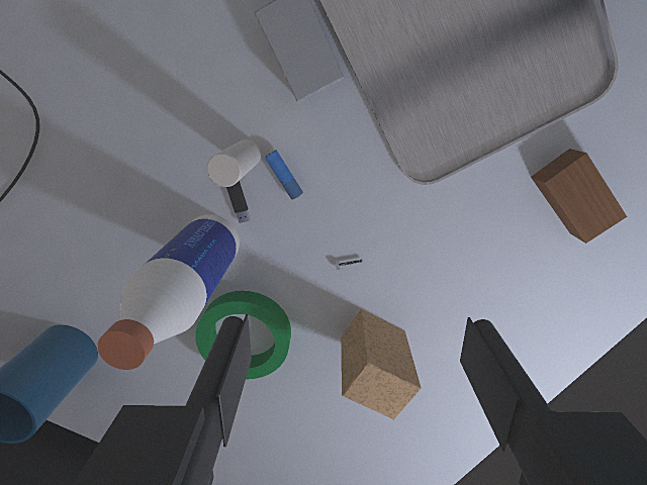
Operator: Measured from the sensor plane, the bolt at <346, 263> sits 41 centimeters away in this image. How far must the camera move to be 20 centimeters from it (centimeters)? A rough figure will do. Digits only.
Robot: 21
